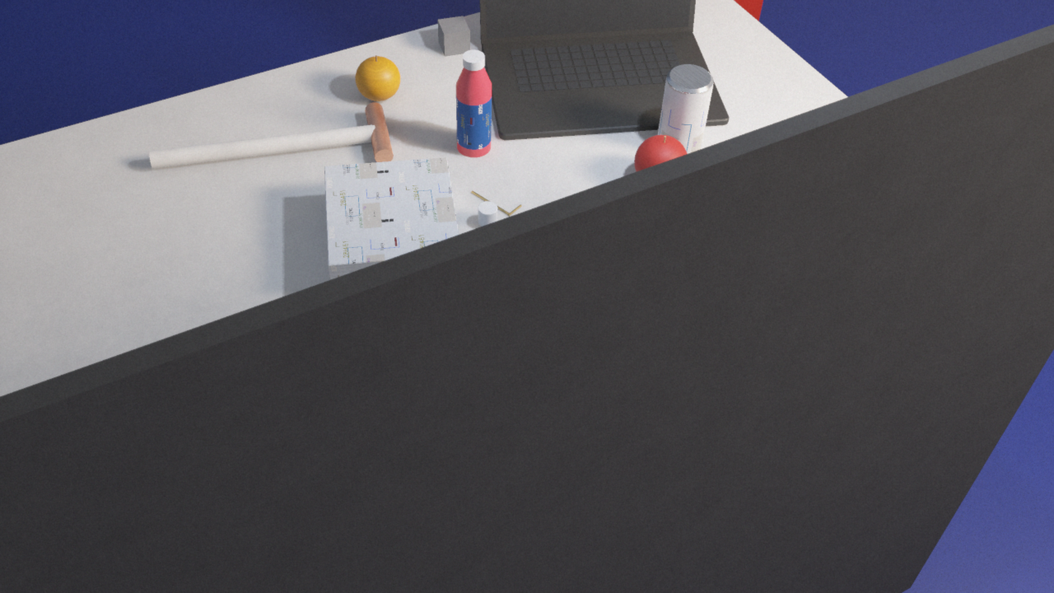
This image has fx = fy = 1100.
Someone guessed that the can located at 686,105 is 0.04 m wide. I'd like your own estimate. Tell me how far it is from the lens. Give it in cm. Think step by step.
True size ≈ 6.4 cm
Edge pixels: (663, 103), (707, 112)
Size in pixels = √((707 − 663)² + (112 − 103)²) = 45 px
Distance = focal length × true size / size in pixels = 1100 × 6.4 / 45 = 156.4 cm
